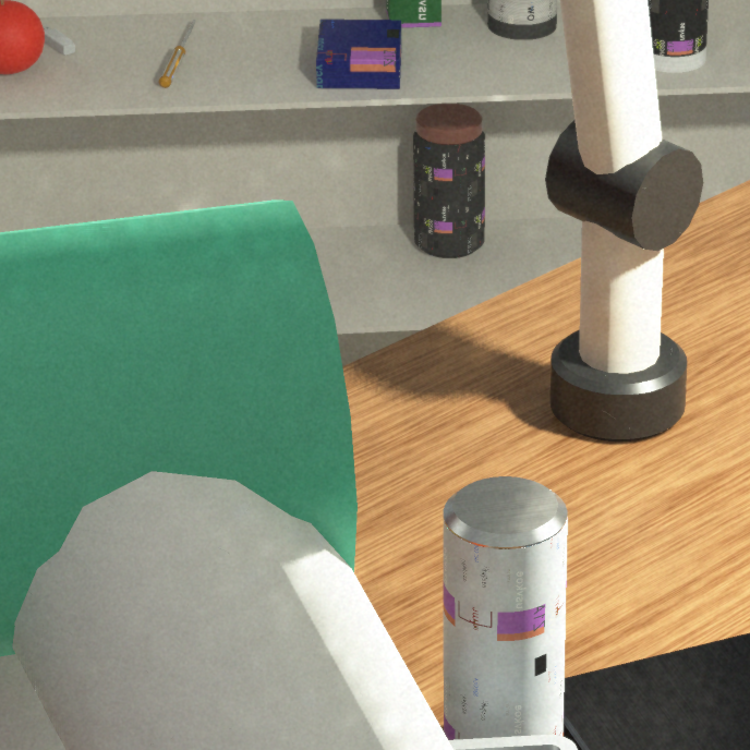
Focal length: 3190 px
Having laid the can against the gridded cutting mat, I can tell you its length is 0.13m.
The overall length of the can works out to 0.13m.
